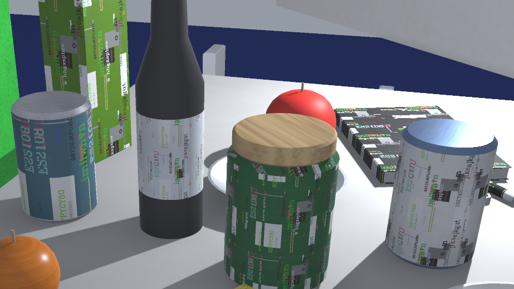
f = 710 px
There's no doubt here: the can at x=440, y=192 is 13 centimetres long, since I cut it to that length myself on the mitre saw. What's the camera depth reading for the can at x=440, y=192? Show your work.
Real size ≈ 13.0 cm, as given
Edges: (424, 267), (453, 120)
Size in the image = √((453 - 424)² + (267 - 120)²) = 150 px
Distance = focal length · real size / size in the image = 710 · 13.0 / 150 = 61.5 cm
